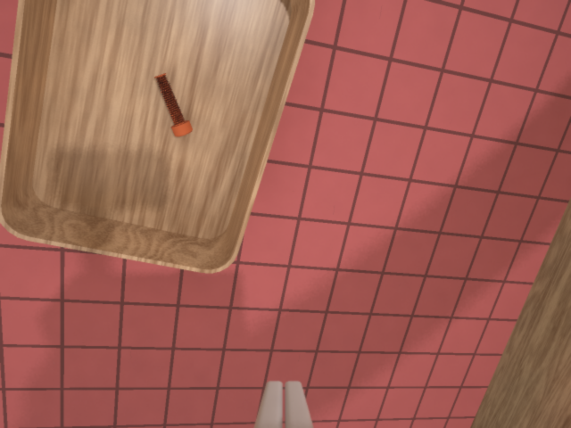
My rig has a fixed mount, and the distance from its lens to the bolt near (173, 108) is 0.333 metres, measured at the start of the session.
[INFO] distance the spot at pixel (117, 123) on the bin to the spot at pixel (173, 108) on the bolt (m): 0.05
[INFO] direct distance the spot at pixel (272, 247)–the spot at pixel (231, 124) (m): 0.129
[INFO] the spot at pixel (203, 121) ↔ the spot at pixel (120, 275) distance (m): 0.168
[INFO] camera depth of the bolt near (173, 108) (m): 0.333
